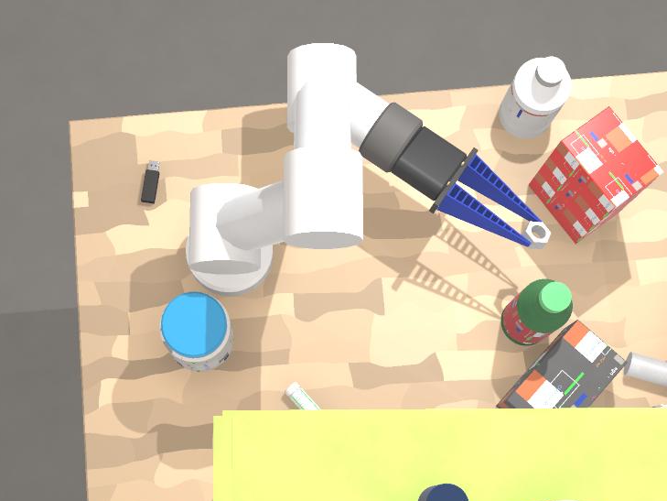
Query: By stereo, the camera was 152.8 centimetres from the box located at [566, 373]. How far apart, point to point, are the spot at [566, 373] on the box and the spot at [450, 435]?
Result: I get 60.2 centimetres.
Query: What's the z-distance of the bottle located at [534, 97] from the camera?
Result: Depth: 155 centimetres.
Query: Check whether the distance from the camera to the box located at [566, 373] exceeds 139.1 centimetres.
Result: Yes
